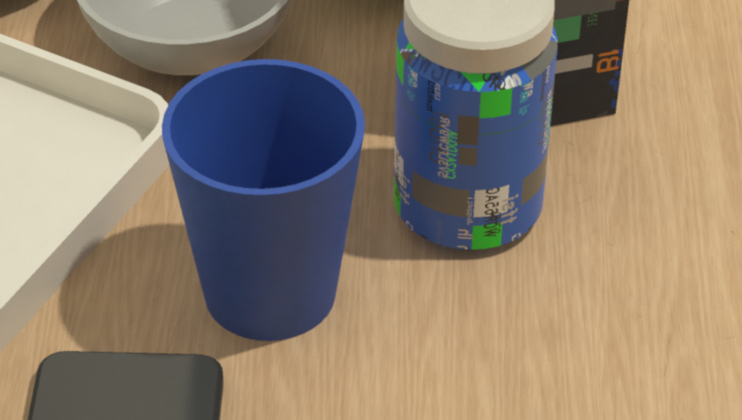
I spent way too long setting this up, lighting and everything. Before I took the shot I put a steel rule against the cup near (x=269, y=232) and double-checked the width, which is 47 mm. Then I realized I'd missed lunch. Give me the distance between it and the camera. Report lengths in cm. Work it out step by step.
True size ≈ 4.7 cm (your figure)
Edge pixels: (174, 183), (349, 214)
Apparent size = √((349 − 174)² + (214 − 183)²) = 178 px
Focal length ≈ 2020 px
Depth = focal length × true size / apparent size = 2020 × 4.7 / 178 = 53.3 cm
